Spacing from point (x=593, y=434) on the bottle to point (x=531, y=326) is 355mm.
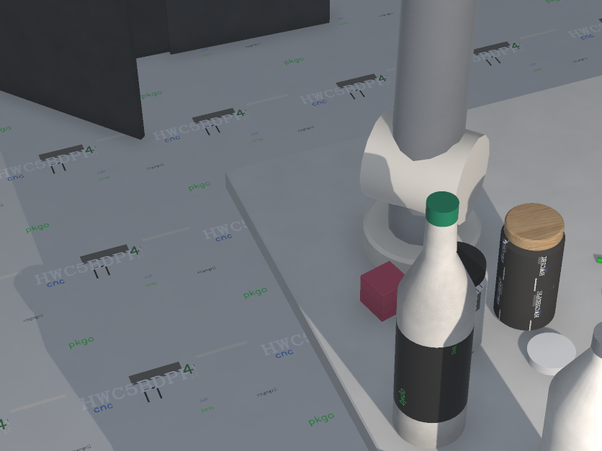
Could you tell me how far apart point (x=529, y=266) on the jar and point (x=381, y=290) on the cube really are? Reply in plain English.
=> The direct distance between point (x=529, y=266) on the jar and point (x=381, y=290) on the cube works out to 148mm.
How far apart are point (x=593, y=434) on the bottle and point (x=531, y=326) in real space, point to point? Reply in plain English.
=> A string stretched from point (x=593, y=434) on the bottle to point (x=531, y=326) would measure 355mm.
